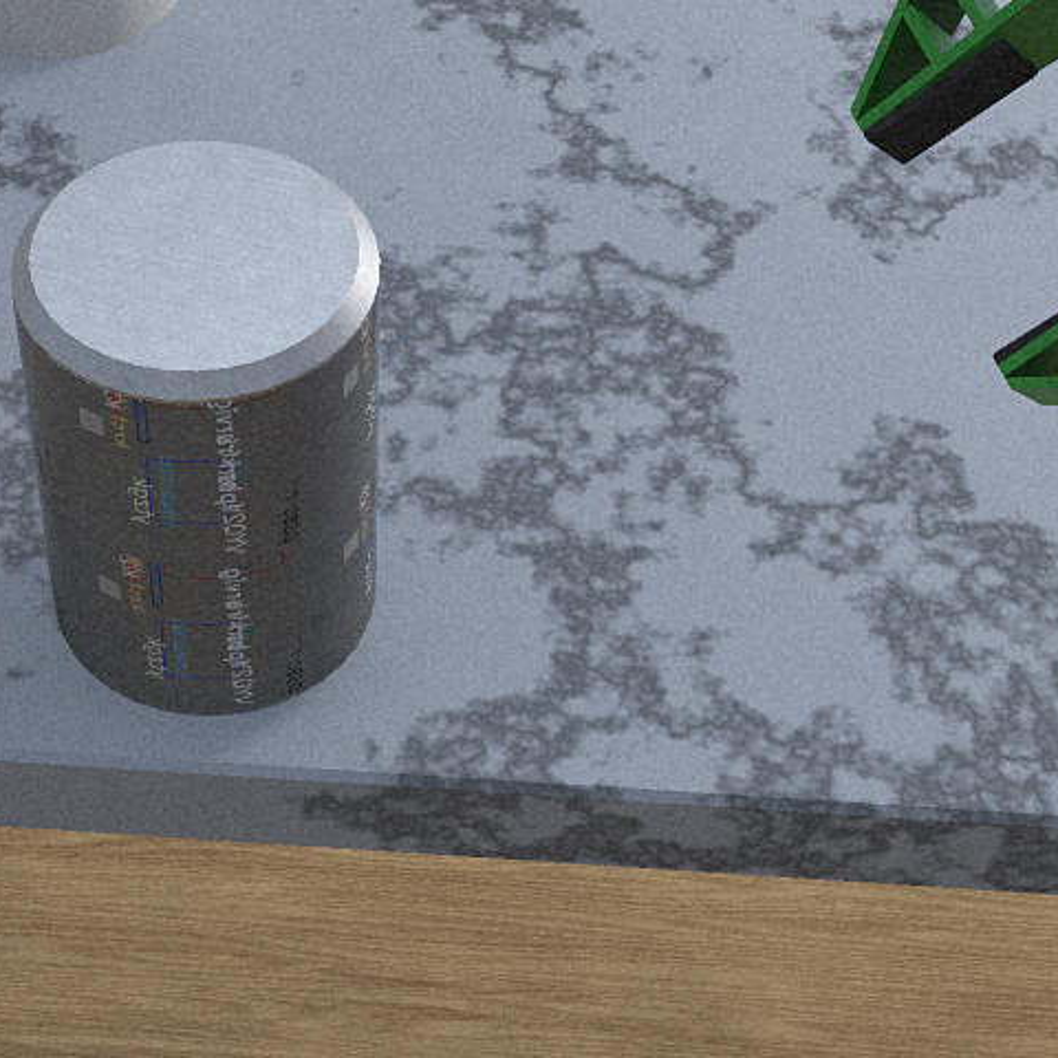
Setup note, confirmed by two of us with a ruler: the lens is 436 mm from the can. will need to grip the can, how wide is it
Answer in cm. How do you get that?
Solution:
Distance = 43.6 cm (from the question)
Opposite edges: (31, 428), (378, 428)
Apparent size = 378 - 31 = 347 px
Focal length ≈ 2660 px
Physical size = distance · apparent size / focal length = 43.6 · 347 / 2660 = 5.7 cm
